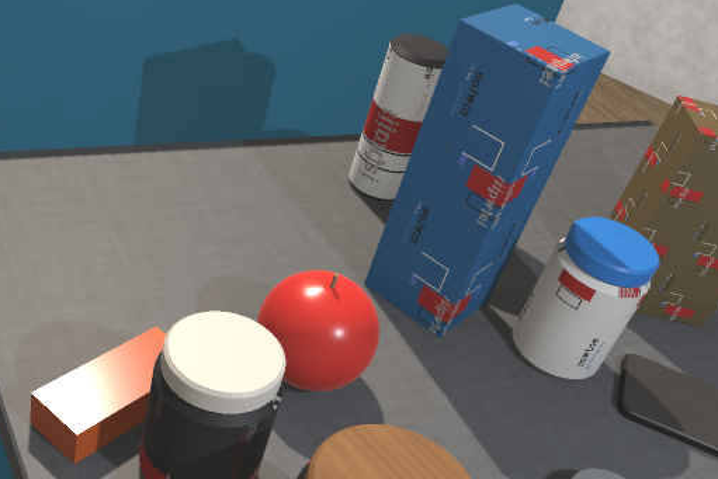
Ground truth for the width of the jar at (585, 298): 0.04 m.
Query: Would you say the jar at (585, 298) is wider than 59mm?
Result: no
